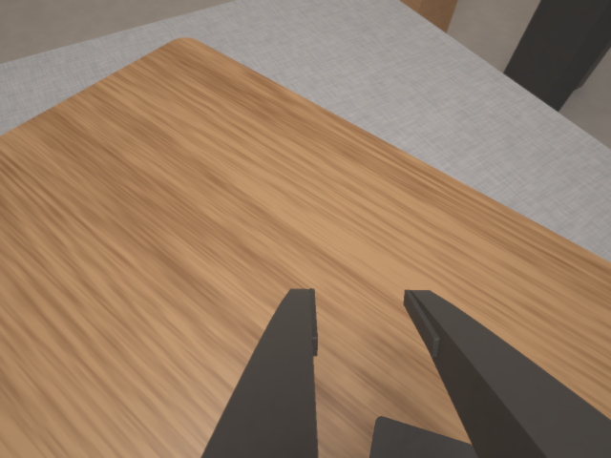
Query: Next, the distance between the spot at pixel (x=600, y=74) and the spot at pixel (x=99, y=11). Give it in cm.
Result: ~252.6 centimeters
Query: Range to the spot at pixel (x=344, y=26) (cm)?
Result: About 40.7 centimeters from the camera.
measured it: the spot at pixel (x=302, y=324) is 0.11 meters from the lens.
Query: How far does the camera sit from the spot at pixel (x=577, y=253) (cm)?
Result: 26.5 centimeters from the camera.
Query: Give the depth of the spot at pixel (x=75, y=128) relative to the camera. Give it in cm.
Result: 31.3 centimeters.
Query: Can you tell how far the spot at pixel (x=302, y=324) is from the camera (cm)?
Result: It's 11 centimeters, as stated.
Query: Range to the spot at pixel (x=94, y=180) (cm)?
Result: The camera is 28.5 centimeters from the spot at pixel (x=94, y=180).
